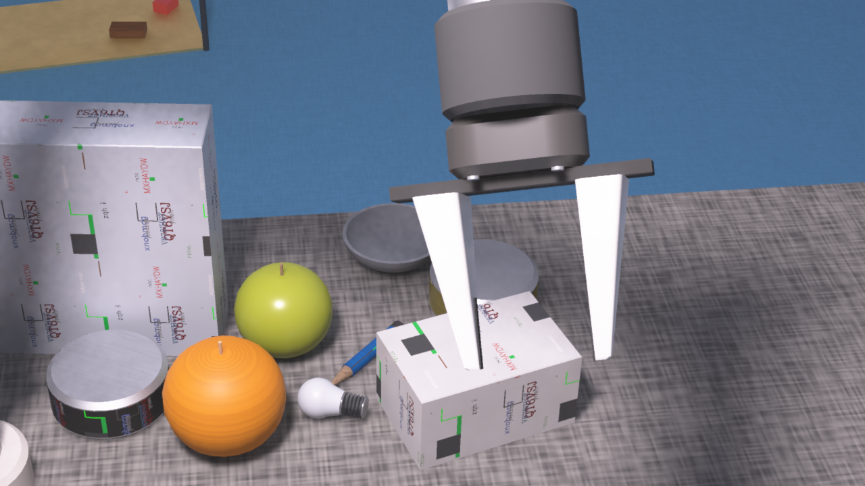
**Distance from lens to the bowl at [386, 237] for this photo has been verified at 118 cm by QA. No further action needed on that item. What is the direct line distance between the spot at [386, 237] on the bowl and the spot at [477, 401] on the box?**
26 cm.

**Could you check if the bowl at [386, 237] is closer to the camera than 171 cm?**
Yes.

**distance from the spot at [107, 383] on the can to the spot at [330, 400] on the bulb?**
15 cm.

